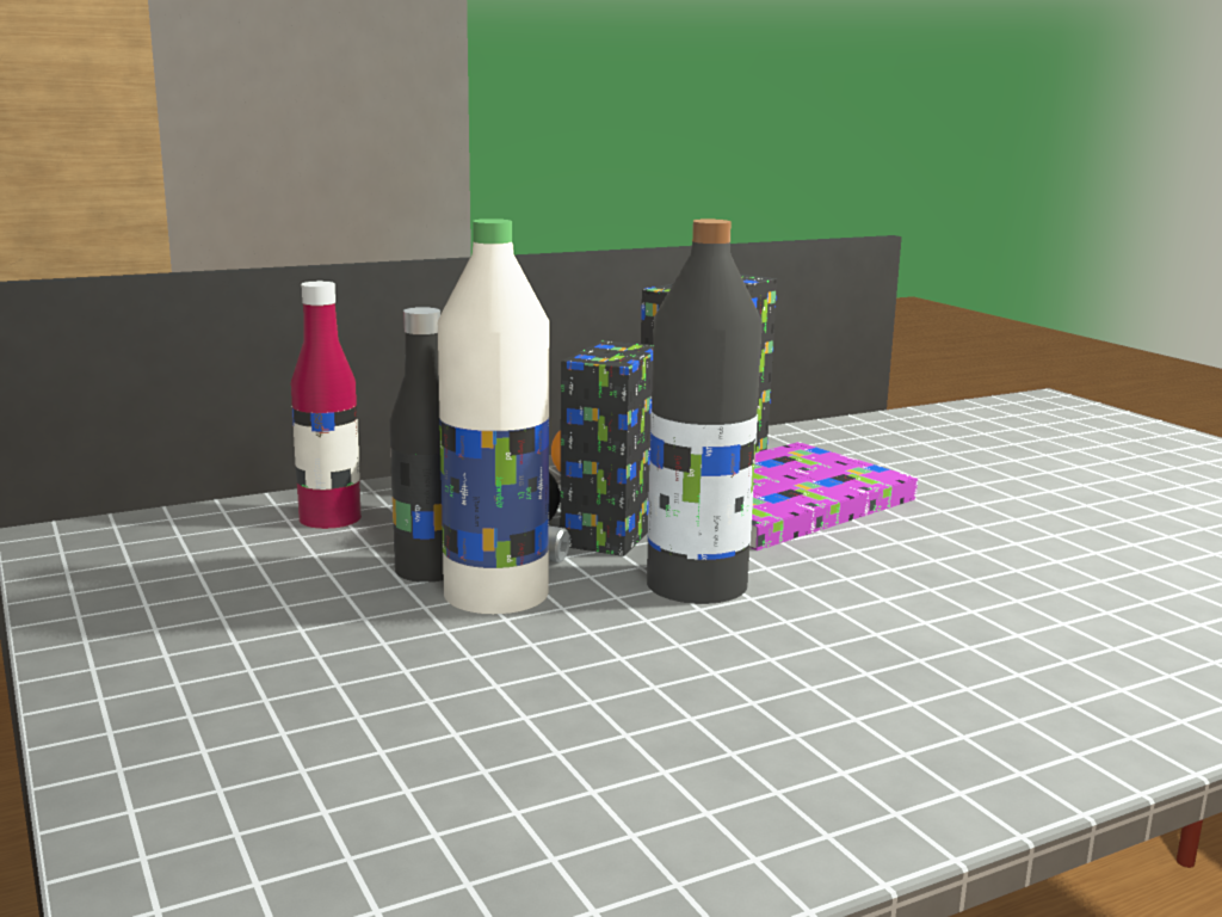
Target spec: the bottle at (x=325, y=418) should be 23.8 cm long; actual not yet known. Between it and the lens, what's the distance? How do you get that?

Real span ≈ 23.5 cm
Edge pixels: (317, 281), (331, 528)
Apparent span = √((331 − 317)² + (528 − 281)²) = 247 px
Focal length ≈ 1230 px
Distance from the camera = focal length × real span / apparent span = 1230 × 23.5 / 247 = 117.0 cm
